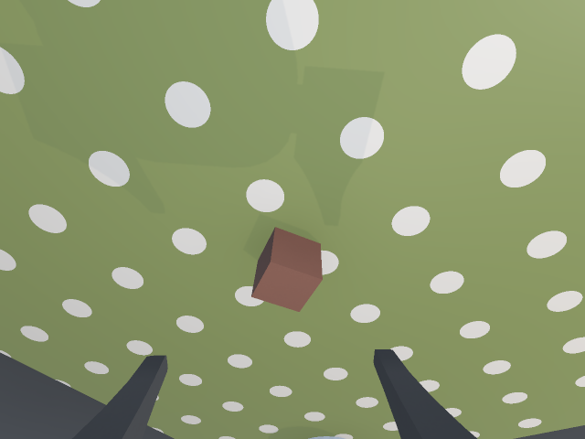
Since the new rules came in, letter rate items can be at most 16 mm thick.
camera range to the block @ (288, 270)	129 mm
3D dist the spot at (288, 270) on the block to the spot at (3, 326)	194 mm
